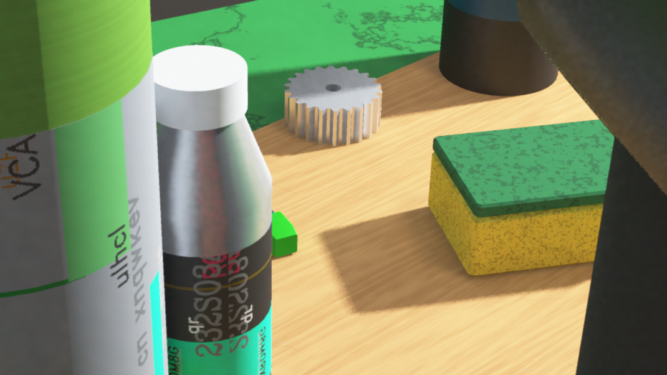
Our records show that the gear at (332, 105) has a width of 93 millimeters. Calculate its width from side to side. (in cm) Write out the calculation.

Real size = 9.3 cm (as stated)
So the width is 9.3 cm.
